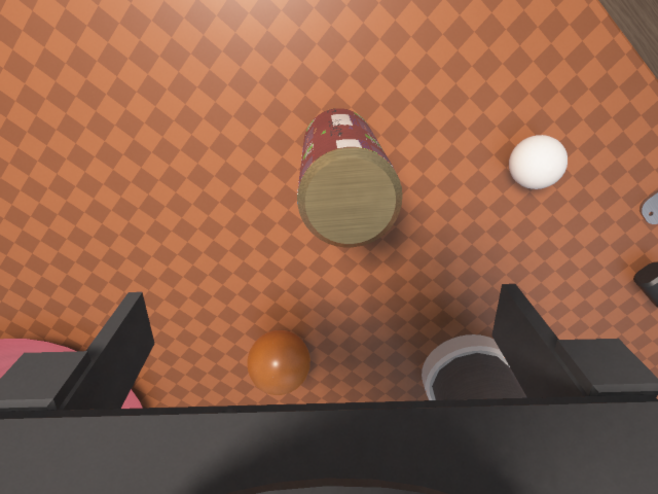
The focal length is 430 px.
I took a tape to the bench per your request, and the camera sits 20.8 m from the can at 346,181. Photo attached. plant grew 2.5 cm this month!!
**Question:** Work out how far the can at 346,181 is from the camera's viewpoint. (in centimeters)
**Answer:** About 20.8 cm, going by the photo. Is 20.8 m a typo?

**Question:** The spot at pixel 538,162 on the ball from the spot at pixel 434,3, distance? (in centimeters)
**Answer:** roughly 13.1 cm

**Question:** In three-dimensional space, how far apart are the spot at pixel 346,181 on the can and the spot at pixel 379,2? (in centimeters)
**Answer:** Around 16.1 cm.

